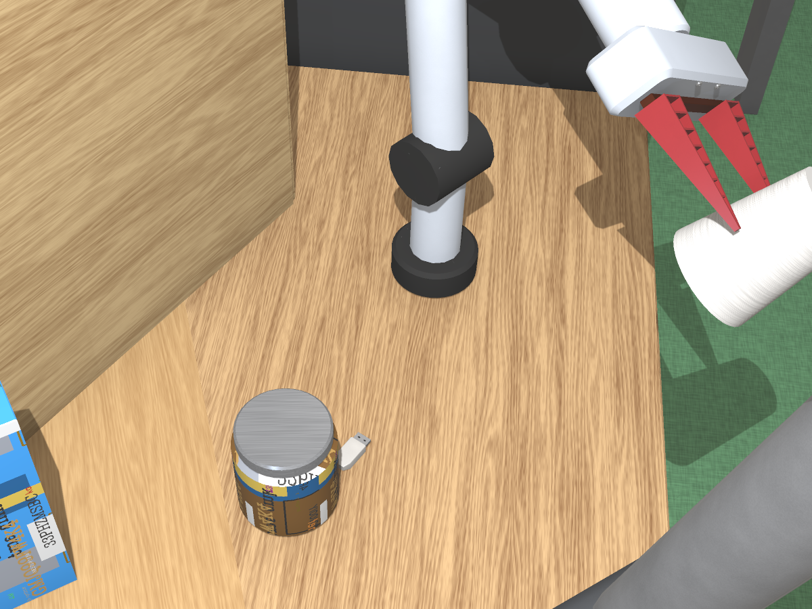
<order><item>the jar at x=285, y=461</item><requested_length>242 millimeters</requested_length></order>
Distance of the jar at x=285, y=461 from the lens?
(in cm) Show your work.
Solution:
Real size ≈ 12.3 cm
Endpoints: (283, 388), (286, 535)
Apparent size = sqrt((286 - 283)^2 + (535 - 388)^2) = 147 px
Focal length ≈ 1170 px
Depth = focal length * real size / apparent size = 1170 * 12.3 / 147 = 97.9 cm
